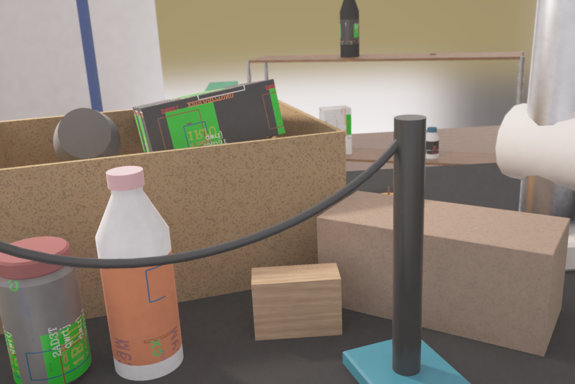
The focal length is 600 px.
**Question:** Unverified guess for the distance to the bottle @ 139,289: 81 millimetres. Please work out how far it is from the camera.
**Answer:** 503 millimetres

